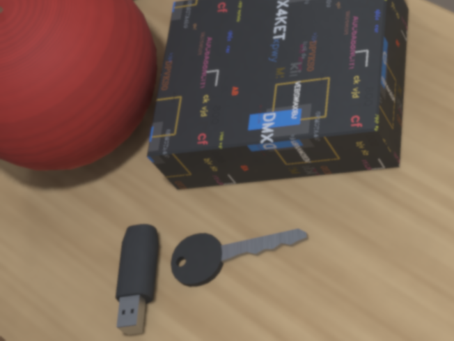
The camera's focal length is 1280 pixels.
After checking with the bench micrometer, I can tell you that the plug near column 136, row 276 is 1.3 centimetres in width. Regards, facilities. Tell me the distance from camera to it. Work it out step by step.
True size = 1.3 cm (your figure)
Endpoints: (118, 277), (154, 280)
Size in pixels = √((154 − 118)² + (280 − 277)²) = 36 px
Distance from the camera = focal length × true size ÷ size in pixels = 1280 × 1.3 ÷ 36 = 46.2 cm
